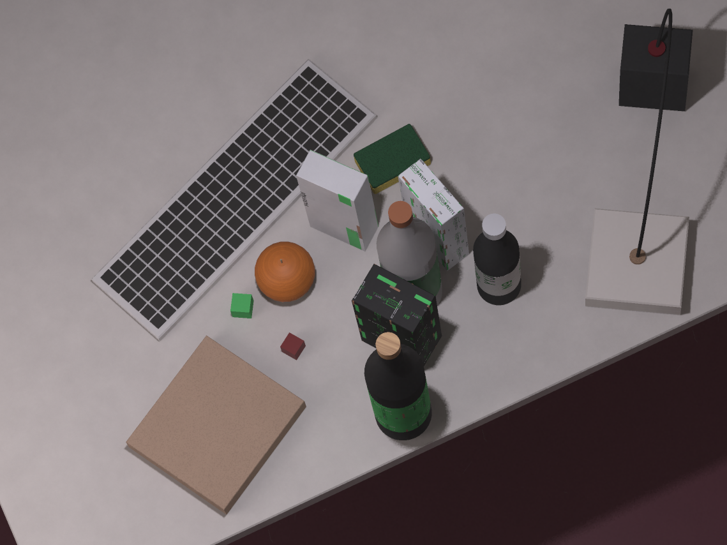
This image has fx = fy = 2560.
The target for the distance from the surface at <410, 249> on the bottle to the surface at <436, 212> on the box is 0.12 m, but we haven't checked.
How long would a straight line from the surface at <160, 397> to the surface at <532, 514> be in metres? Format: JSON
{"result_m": 0.81}

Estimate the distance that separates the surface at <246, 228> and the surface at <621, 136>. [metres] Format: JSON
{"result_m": 0.53}

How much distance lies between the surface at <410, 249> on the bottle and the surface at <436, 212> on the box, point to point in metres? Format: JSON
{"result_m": 0.09}

